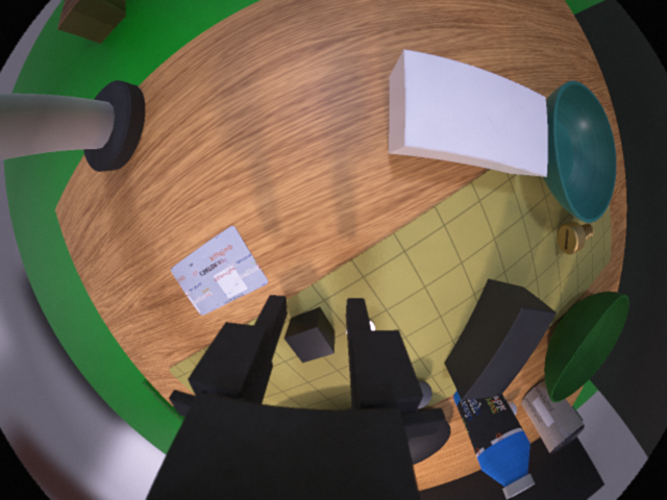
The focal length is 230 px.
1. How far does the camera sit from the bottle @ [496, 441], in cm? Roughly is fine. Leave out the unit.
13
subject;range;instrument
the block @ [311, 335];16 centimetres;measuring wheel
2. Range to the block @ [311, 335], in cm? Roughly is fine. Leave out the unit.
16
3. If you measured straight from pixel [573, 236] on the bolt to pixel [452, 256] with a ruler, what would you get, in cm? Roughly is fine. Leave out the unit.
13
